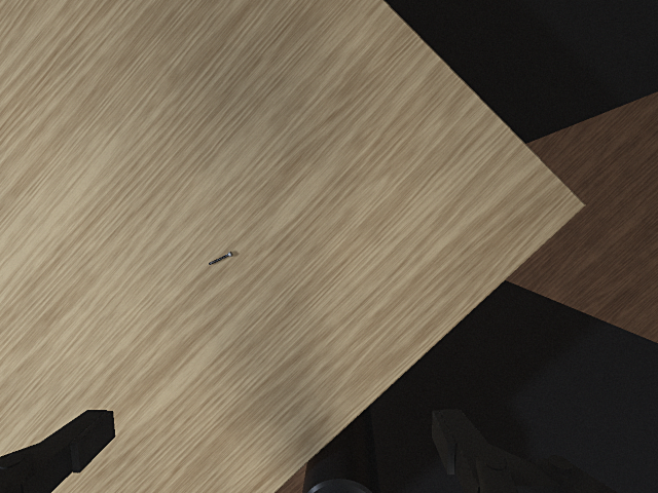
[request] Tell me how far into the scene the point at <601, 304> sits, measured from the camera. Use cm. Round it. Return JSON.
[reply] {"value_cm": 122}
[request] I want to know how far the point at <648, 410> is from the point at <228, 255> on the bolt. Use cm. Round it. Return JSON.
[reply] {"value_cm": 55}
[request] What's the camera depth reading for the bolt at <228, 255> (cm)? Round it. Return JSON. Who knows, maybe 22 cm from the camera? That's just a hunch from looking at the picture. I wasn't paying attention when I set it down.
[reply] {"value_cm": 35}
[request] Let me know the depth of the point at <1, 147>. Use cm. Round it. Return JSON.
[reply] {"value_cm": 35}
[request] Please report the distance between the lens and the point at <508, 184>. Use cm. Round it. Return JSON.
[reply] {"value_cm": 33}
